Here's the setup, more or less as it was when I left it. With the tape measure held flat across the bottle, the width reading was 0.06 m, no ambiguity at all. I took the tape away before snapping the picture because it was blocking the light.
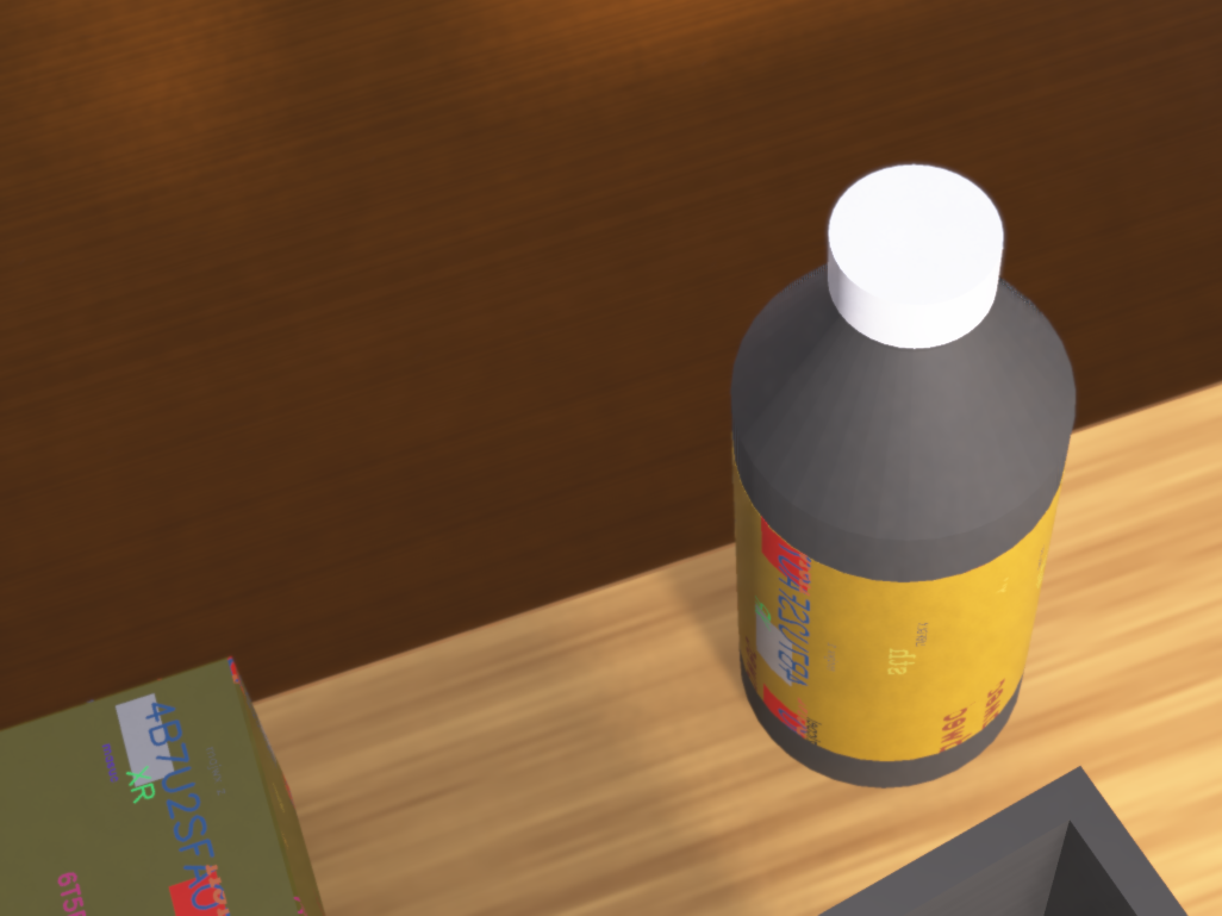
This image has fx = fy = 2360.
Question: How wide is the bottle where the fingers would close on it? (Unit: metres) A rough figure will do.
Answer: Based on your figure, 0.06 m.

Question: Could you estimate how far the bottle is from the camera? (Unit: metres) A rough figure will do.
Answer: 0.41 m.

